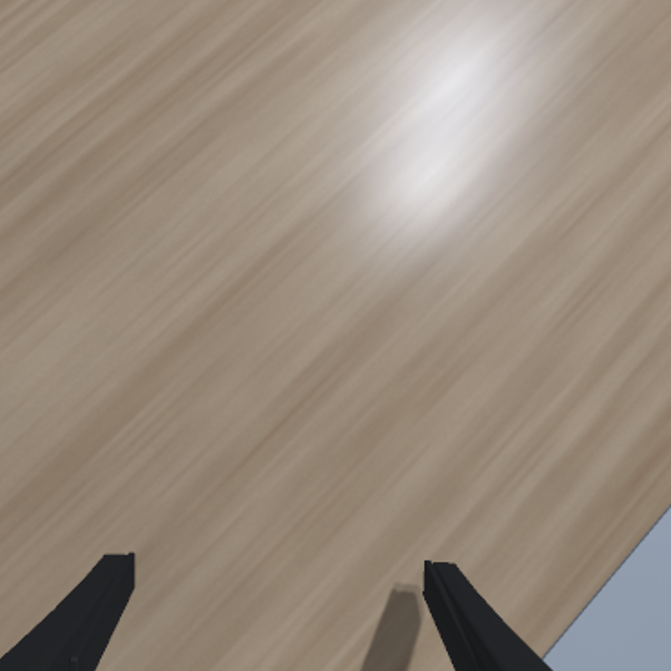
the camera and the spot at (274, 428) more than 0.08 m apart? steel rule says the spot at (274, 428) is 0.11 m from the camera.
yes
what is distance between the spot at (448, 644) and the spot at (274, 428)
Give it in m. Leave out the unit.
0.05
